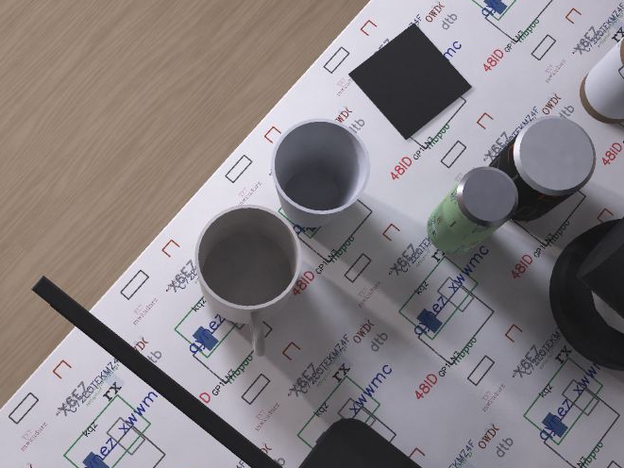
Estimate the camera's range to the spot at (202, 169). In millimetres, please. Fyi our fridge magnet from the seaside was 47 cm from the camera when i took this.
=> 1791
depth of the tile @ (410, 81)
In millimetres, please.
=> 952
